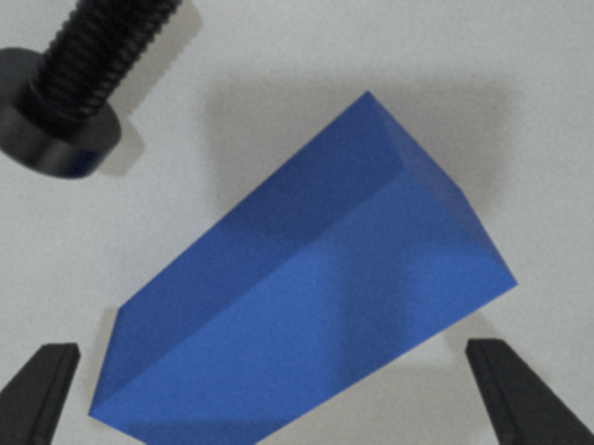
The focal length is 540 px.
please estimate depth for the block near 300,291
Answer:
About 0.117 m from the camera.
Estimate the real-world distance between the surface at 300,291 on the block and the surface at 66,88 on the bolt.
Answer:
About 0.064 m, straight-line.
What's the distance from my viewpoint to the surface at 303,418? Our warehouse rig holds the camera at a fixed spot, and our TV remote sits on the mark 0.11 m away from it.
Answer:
Approximately 0.21 m.
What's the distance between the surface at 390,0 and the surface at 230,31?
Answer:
Around 0.037 m.
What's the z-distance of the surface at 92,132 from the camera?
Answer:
0.114 m from the camera.
